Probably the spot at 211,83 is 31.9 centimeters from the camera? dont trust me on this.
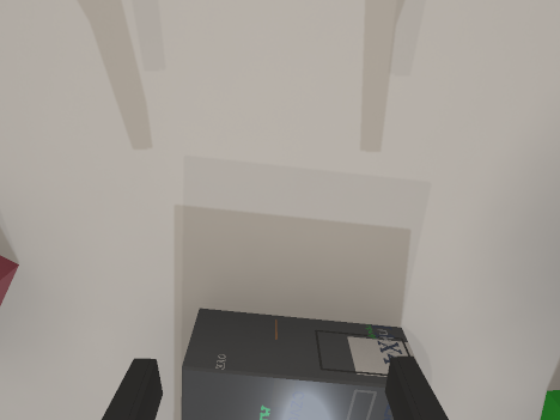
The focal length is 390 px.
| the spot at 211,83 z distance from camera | 12.4 centimeters |
